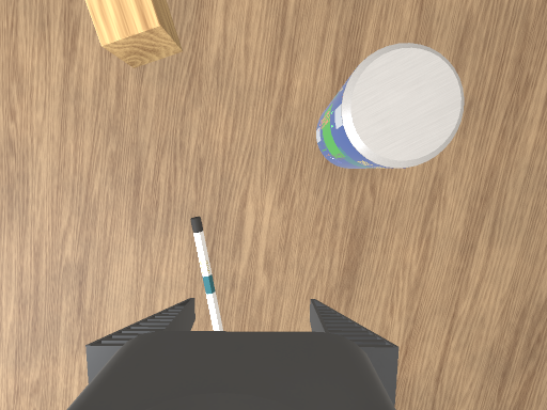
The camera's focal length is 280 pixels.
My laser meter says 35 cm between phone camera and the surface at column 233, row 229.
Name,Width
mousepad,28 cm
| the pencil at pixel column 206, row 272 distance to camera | 35 cm |
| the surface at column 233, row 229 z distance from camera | 35 cm |
